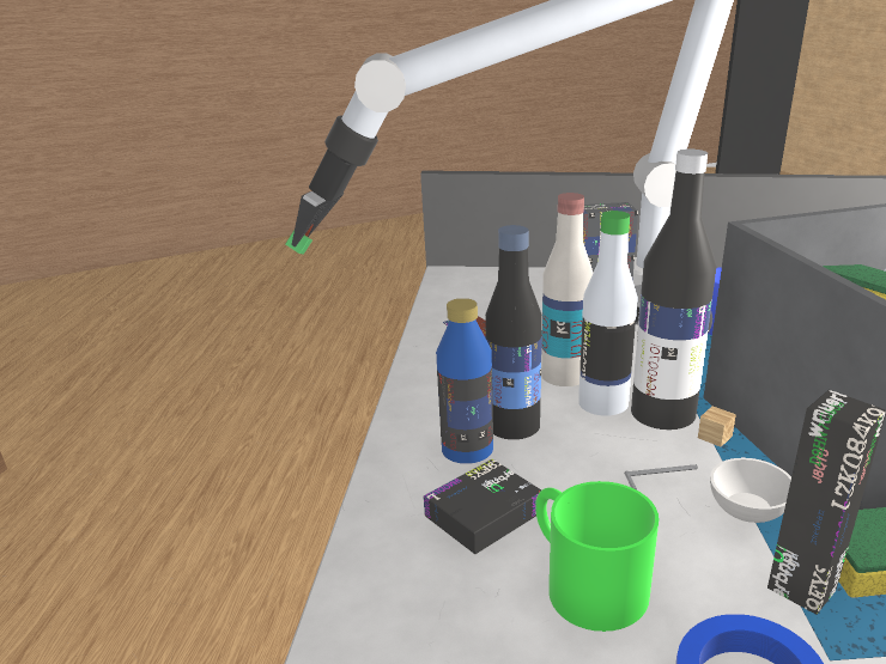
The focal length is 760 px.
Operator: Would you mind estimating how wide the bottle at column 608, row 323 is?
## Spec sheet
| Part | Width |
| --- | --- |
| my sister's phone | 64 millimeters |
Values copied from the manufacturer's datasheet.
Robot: 56 millimeters
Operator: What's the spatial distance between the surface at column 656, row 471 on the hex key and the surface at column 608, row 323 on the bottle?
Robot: 169 millimeters
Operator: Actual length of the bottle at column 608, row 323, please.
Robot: 234 millimeters
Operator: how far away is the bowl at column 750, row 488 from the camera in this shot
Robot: 762 millimeters
